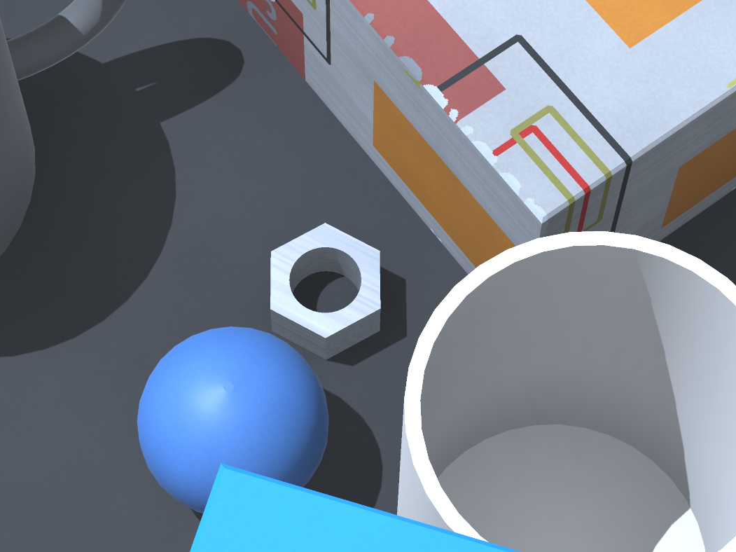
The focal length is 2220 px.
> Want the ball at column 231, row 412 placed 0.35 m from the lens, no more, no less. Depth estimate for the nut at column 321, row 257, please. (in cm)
The z-distance from the camera to the nut at column 321, row 257 is 52.7 cm.
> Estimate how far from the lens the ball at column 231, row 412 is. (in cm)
The distance from the camera to the ball at column 231, row 412 is 47.5 cm.
